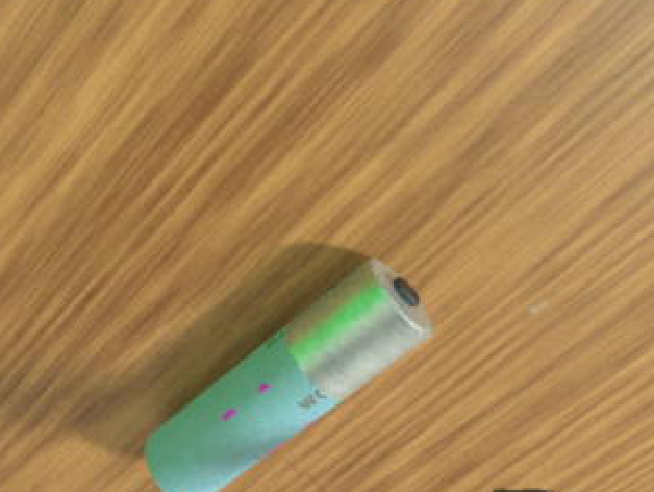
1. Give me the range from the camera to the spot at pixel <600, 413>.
Approximately 130 mm
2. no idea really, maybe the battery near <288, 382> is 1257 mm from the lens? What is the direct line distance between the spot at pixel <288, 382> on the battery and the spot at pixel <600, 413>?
Approximately 59 mm
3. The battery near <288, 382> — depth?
Approximately 105 mm
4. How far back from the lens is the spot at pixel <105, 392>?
Approximately 120 mm
